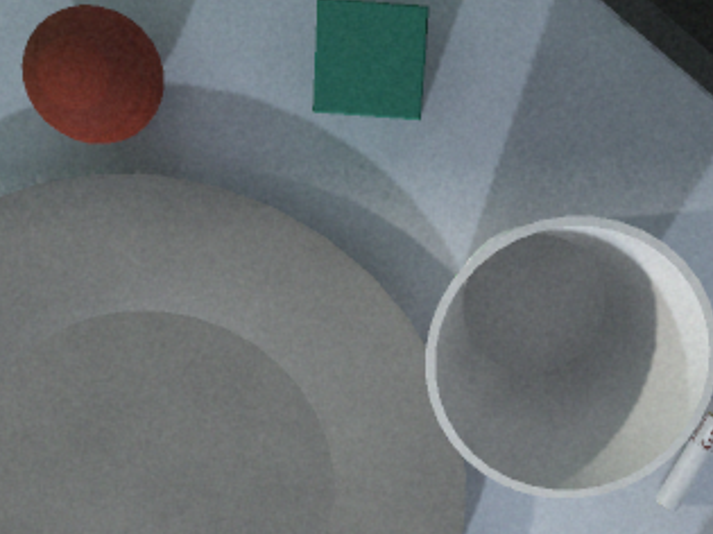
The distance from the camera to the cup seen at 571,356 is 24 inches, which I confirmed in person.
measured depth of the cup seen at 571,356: 24 inches
